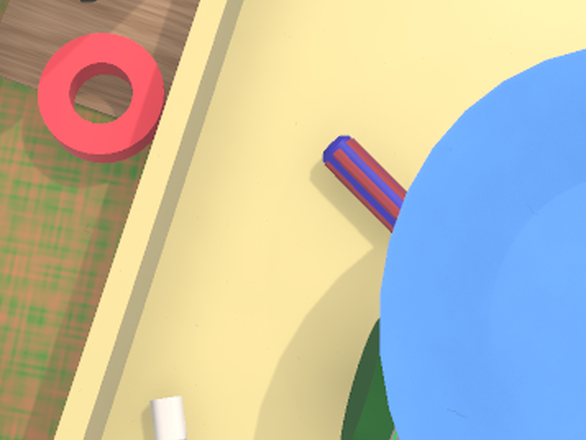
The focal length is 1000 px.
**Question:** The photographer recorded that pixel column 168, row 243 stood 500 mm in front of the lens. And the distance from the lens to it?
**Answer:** 500 mm

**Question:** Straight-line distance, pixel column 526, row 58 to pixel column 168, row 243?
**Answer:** ~208 mm

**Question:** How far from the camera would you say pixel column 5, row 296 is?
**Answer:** ~494 mm

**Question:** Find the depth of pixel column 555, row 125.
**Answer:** ~444 mm

